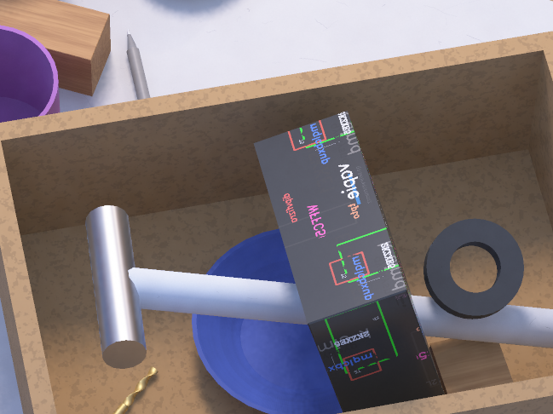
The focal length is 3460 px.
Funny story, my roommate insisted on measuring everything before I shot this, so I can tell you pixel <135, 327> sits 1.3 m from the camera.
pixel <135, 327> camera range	1.3 m.
